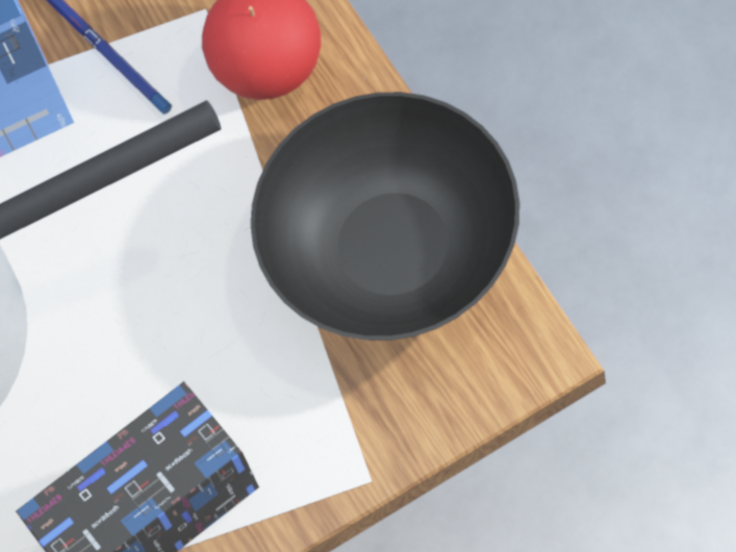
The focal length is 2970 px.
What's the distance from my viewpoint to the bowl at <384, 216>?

7 feet.

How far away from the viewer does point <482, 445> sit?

Approximately 7 feet.

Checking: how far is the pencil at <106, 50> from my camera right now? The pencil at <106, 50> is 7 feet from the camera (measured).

The camera is 7 feet from the pencil at <106, 50>.

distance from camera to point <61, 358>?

7 feet from the camera.

